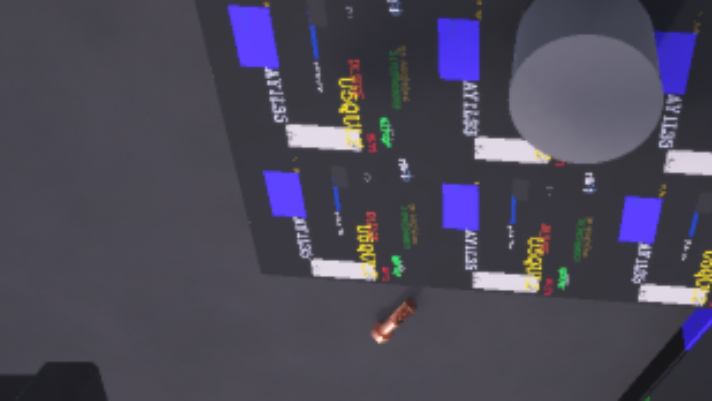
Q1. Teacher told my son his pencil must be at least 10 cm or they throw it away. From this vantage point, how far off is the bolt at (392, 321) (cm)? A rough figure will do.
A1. 29

